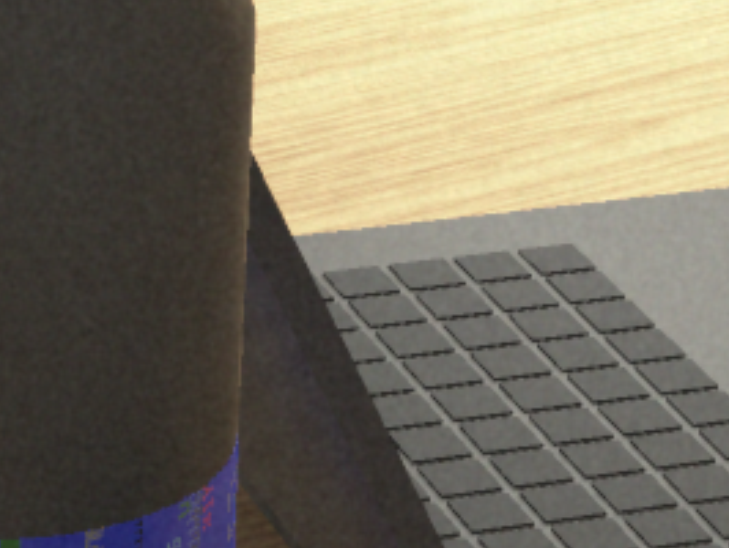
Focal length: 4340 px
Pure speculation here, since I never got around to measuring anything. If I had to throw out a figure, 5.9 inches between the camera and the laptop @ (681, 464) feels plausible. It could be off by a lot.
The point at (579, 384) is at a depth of 43.7 inches.
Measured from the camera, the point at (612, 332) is 45 inches away.
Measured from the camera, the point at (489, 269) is 46.2 inches away.
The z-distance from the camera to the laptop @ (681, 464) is 42.3 inches.
